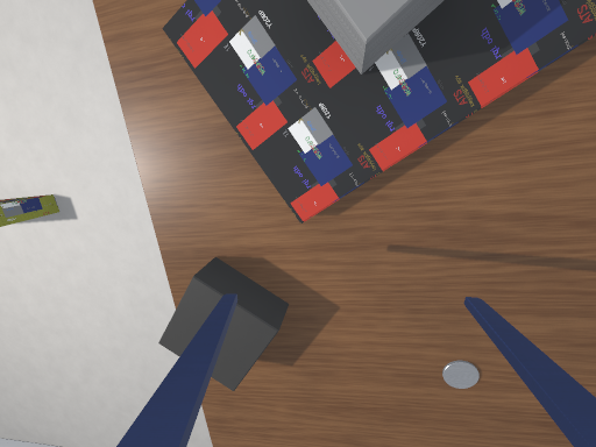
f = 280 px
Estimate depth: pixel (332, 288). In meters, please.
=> around 0.186 m
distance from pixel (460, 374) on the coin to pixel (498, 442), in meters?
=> around 0.067 m
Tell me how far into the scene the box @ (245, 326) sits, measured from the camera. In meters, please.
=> around 0.171 m
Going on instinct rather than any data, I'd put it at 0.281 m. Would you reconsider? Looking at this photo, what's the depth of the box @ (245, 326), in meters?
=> around 0.171 m
